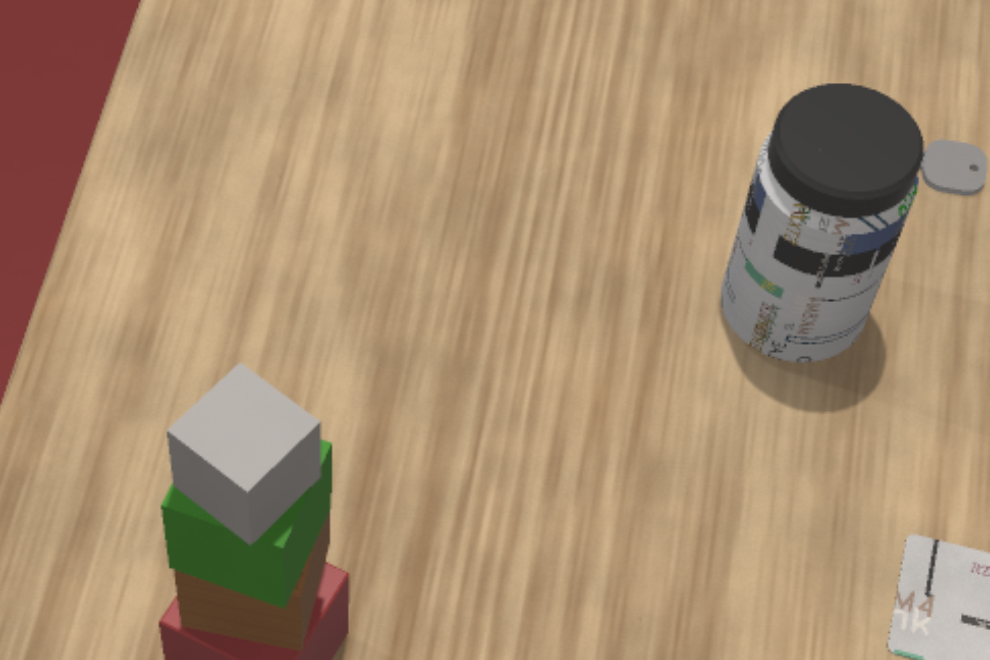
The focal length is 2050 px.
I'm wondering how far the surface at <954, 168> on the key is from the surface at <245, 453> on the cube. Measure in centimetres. 42.2 centimeters
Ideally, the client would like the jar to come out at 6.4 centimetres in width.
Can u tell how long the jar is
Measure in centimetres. 11.7 centimeters
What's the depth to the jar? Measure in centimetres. 76.4 centimeters
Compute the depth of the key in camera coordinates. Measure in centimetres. 89.3 centimeters
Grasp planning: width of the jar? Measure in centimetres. 5.8 centimeters
